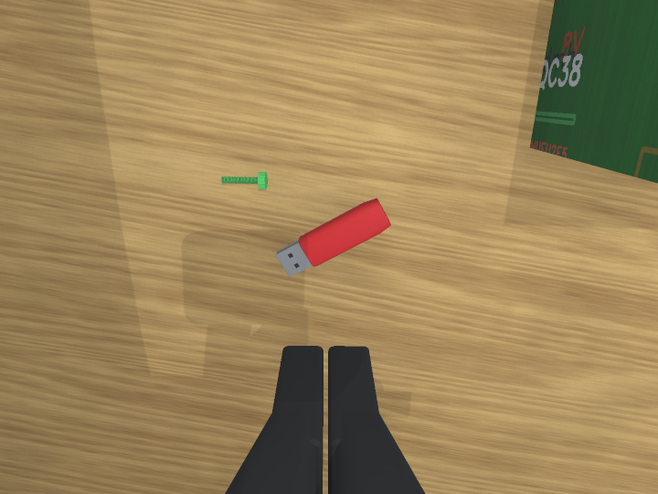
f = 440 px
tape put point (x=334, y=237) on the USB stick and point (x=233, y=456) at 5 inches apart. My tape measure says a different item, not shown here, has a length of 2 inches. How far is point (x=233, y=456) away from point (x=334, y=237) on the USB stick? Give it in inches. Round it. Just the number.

5

